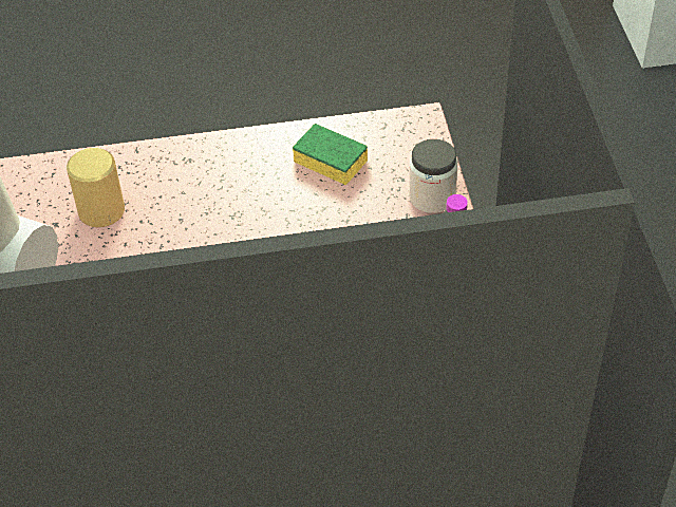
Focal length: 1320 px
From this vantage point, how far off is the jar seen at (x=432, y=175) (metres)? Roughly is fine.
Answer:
2 meters
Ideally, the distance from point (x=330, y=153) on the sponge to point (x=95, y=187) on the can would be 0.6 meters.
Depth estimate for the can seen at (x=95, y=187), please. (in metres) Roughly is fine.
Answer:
2 meters
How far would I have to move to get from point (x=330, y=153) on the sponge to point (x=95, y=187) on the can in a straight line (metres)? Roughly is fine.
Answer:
0.4 meters
